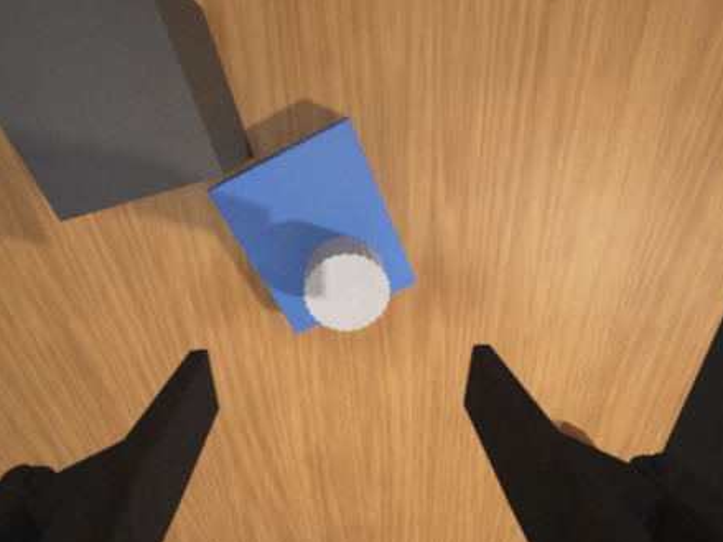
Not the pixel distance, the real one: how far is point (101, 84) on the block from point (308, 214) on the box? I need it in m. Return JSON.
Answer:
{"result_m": 0.084}
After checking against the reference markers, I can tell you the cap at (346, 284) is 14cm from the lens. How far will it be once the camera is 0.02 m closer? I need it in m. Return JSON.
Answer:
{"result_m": 0.12}
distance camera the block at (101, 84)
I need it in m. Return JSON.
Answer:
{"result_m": 0.094}
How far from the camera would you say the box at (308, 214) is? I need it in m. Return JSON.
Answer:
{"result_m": 0.15}
